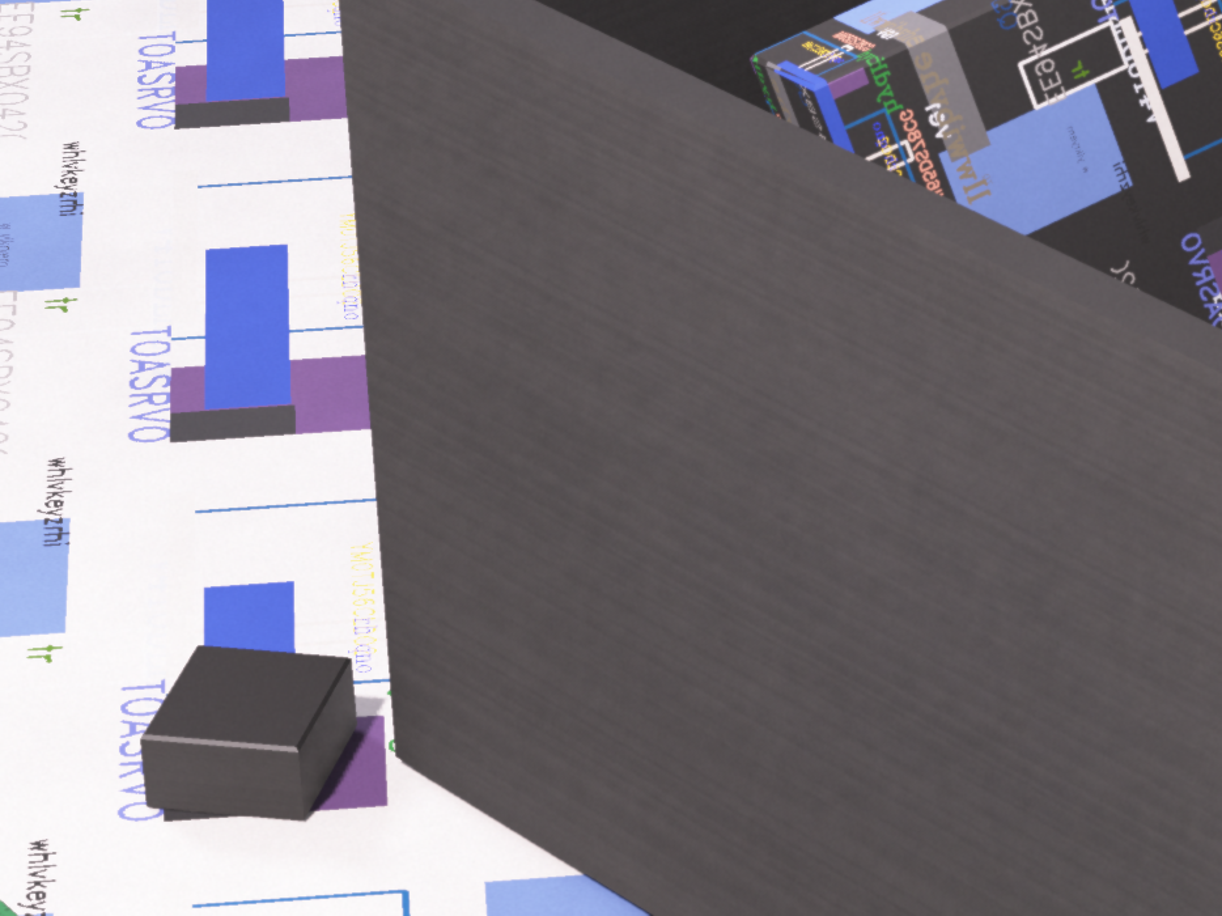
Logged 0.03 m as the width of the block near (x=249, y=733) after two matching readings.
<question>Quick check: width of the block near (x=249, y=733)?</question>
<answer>0.03 m</answer>
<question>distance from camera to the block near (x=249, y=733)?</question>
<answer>Roughly 0.99 m</answer>
